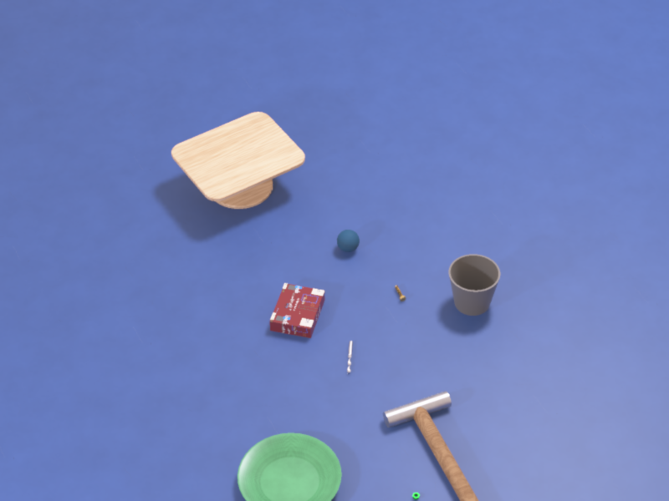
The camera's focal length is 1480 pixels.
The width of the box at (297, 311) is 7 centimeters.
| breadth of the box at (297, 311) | 7 centimeters |
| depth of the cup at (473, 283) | 233 centimeters |
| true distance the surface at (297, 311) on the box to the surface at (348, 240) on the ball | 16 centimeters |
